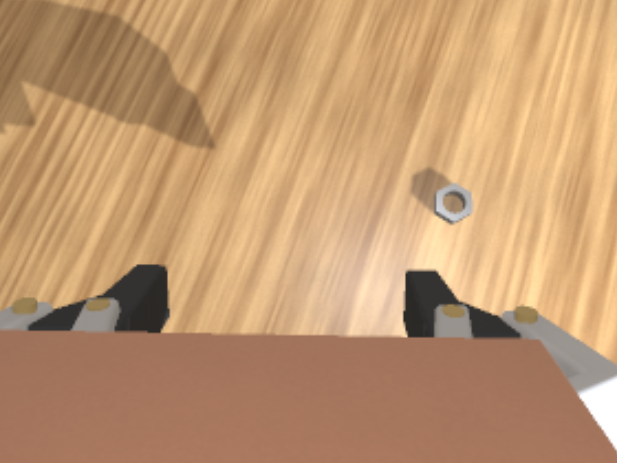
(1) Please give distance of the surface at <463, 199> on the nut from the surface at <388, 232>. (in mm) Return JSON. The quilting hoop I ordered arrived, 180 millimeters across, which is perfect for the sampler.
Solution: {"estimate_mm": 30}
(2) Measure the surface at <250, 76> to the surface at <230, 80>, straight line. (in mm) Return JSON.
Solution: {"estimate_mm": 8}
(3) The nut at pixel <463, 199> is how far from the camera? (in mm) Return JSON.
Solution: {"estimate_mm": 195}
